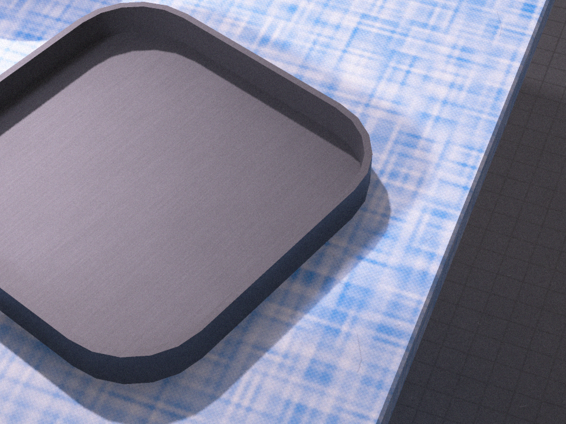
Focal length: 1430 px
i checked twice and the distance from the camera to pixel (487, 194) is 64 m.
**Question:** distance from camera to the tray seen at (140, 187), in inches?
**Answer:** 32.1 in or so.

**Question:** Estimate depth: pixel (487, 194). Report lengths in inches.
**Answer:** 64 m can't be right. It looks like about 64.1 in.

